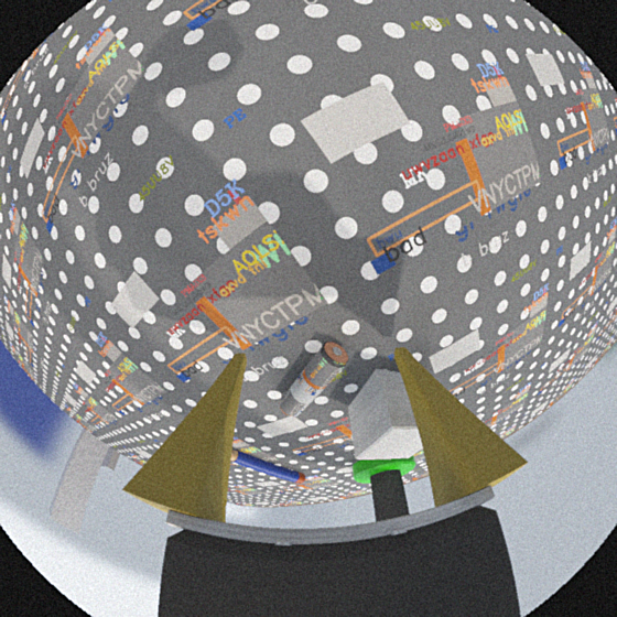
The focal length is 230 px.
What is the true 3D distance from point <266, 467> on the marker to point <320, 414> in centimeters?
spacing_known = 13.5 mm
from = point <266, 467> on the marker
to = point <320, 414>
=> 13.5 mm can't be right. It looks like about 13.5 centimeters.
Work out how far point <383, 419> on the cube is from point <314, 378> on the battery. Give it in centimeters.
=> Approximately 5.1 centimeters.
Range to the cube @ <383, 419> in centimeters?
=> That's 12.7 centimeters.
